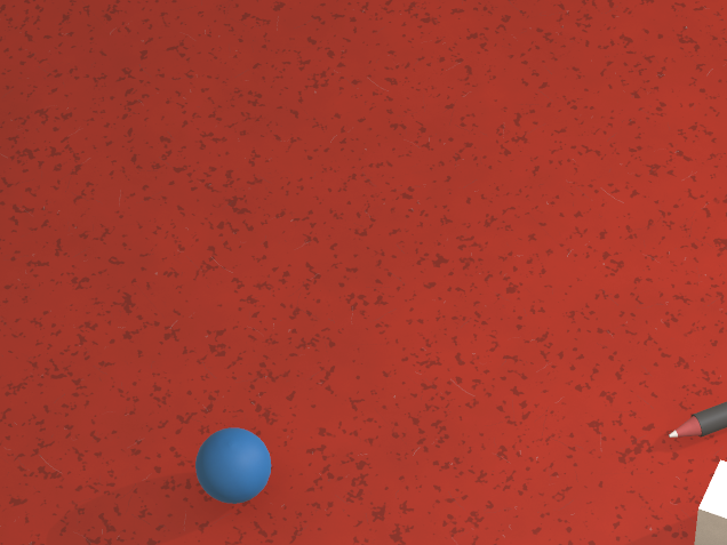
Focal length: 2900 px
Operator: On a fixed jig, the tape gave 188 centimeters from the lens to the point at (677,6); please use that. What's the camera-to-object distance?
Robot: From what you told me, 188 centimeters.
